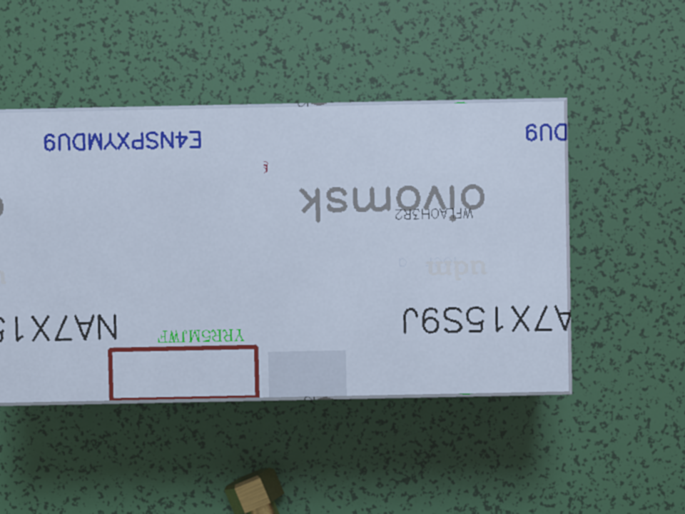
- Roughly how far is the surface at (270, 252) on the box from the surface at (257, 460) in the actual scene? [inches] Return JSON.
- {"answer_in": 4}
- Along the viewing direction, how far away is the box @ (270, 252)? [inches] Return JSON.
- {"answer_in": 15}
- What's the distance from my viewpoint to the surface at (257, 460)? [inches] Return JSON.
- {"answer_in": 19}
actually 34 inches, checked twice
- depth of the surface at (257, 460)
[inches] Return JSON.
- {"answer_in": 34}
